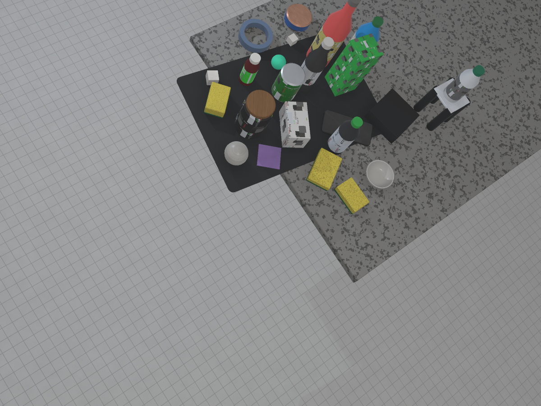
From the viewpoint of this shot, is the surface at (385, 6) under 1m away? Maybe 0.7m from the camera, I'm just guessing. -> No.
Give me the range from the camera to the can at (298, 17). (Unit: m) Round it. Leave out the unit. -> 1.9
